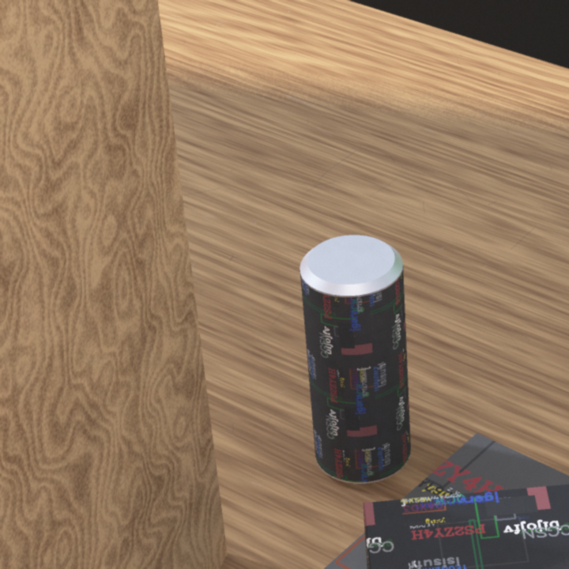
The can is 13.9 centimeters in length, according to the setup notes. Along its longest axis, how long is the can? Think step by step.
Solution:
Physical span = 13.9 cm (your figure)
So the length is 13.9 cm.
